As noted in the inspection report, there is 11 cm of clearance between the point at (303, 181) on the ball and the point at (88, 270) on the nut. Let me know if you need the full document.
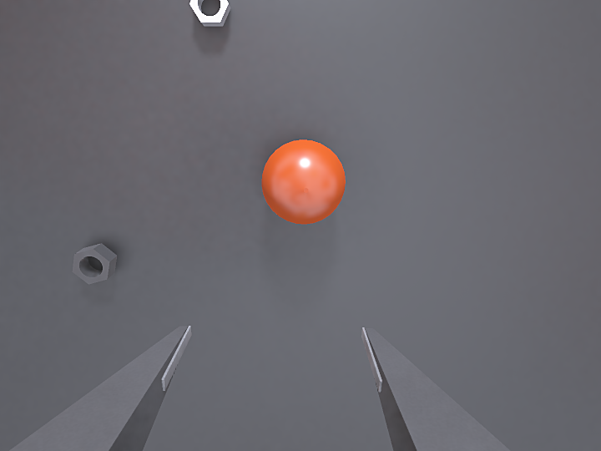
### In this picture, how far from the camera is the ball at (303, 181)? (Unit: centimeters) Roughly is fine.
13

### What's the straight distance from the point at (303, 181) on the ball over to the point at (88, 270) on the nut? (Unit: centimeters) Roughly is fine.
11

